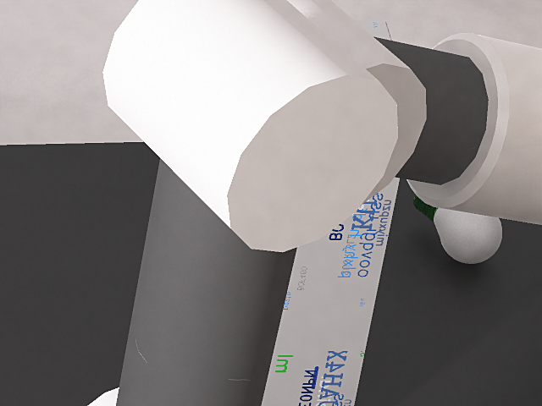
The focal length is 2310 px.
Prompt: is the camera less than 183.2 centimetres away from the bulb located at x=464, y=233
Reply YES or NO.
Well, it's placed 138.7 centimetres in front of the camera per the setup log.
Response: YES.

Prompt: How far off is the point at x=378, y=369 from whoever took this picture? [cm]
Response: 132.4 centimetres.

